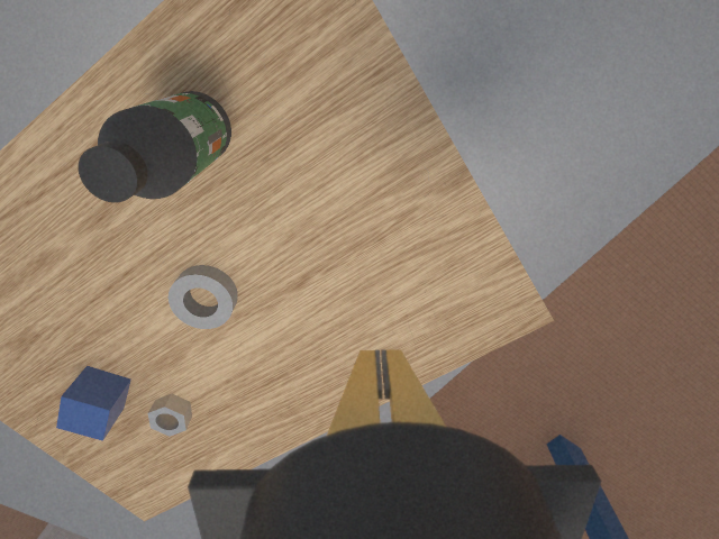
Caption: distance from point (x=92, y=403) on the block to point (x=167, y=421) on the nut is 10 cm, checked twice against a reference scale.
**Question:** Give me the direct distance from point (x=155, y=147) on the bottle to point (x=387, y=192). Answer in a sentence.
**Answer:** It comes to 22 cm.

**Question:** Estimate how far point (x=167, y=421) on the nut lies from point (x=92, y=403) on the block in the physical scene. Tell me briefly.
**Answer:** Using the given value, 10 cm.

